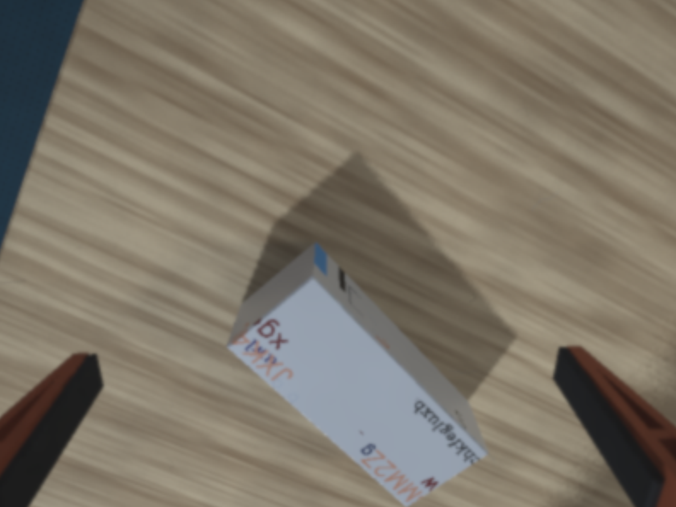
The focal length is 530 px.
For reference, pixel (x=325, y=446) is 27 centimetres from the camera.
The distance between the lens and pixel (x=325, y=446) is 27 centimetres.
